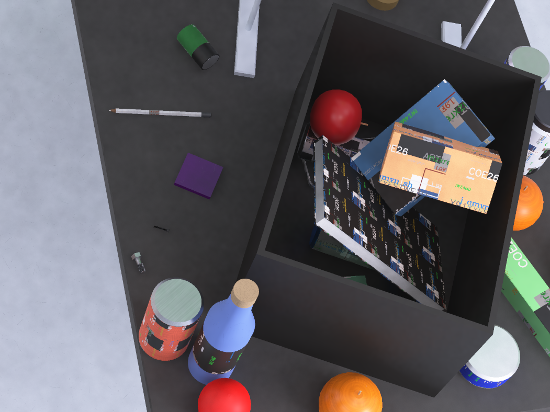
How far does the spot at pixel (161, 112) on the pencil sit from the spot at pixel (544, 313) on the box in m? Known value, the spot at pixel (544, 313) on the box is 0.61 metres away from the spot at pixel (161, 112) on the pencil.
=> 0.61
